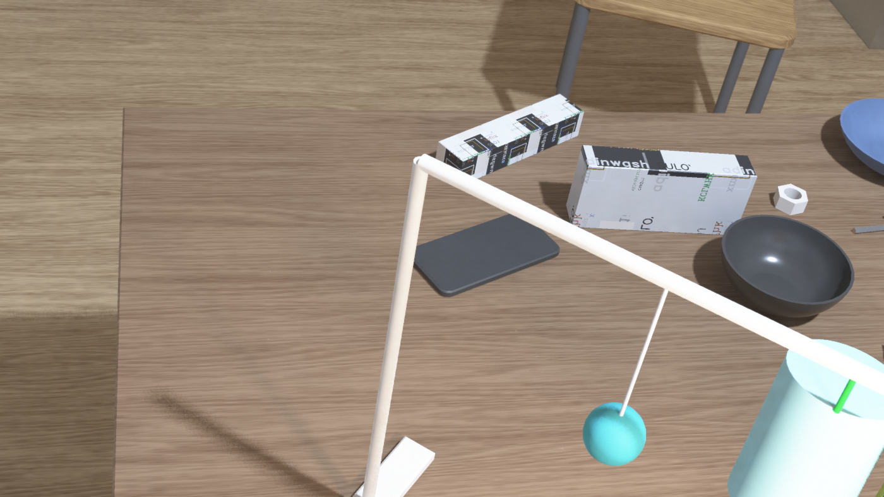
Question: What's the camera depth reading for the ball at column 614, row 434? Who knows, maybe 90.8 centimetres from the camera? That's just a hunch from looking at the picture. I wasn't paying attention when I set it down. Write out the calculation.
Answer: Actual span ≈ 3.9 cm
Edge pixels: (583, 434), (645, 434)
Apparent span = 645 − 583 = 62 px
Focal length ≈ 1180 px
Distance = focal length × actual span / apparent span = 1180 × 3.9 / 62 = 74.2 cm
